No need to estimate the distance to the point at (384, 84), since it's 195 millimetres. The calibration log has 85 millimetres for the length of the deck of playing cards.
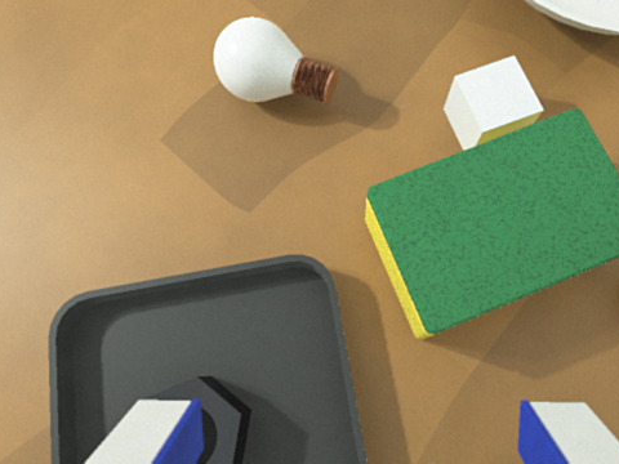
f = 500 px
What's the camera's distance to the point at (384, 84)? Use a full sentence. The point at (384, 84) has a depth from the camera of 195 millimetres.
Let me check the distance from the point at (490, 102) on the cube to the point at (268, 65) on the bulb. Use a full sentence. Measured in 3D, the distance from the point at (490, 102) on the cube to the point at (268, 65) on the bulb is 76 millimetres.
